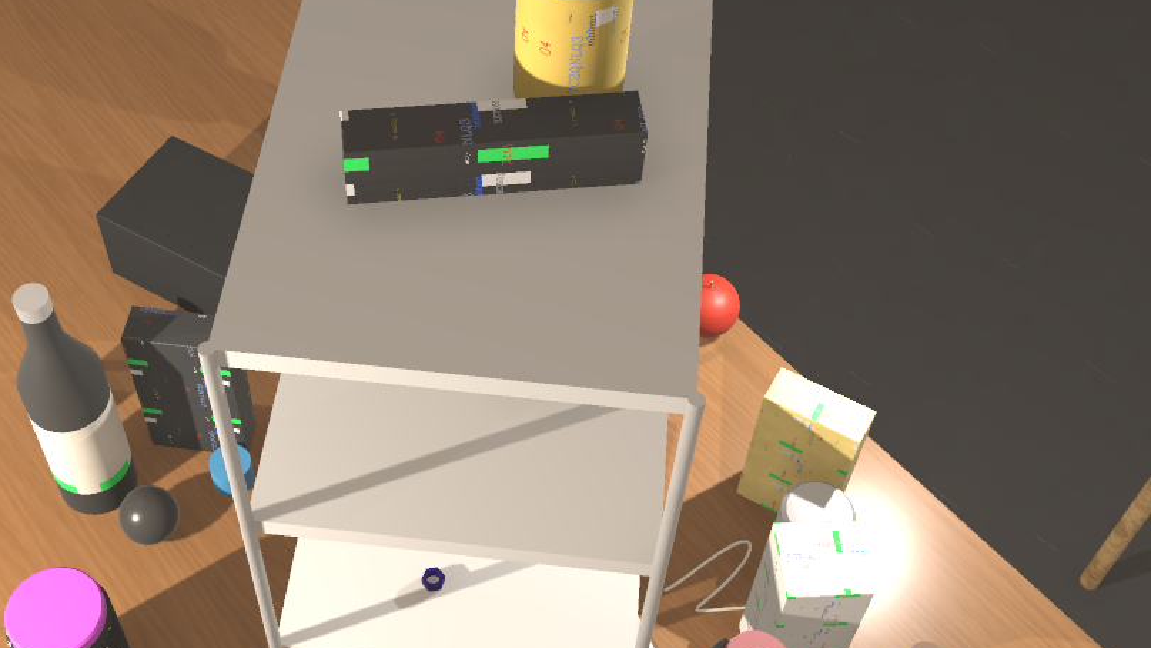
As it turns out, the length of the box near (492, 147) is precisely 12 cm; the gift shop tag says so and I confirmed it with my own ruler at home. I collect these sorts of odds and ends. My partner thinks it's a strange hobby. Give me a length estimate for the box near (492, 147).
12 cm
